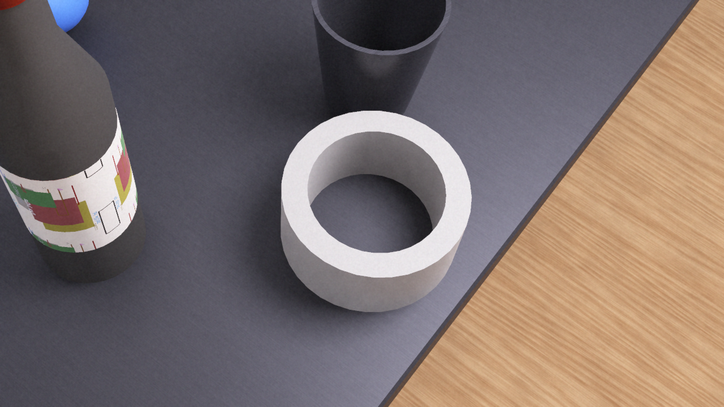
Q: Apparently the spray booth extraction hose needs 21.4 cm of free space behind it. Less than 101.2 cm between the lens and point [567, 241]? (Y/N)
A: N
